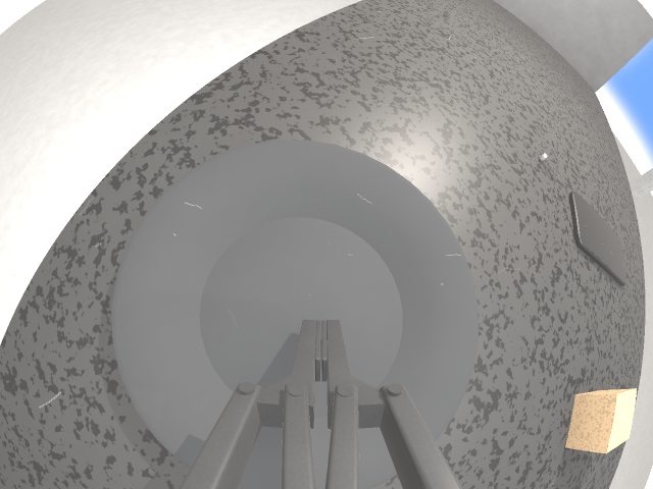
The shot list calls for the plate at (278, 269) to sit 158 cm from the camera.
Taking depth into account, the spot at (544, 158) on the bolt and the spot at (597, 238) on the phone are 11 cm apart.
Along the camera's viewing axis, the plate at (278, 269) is 13 cm out.
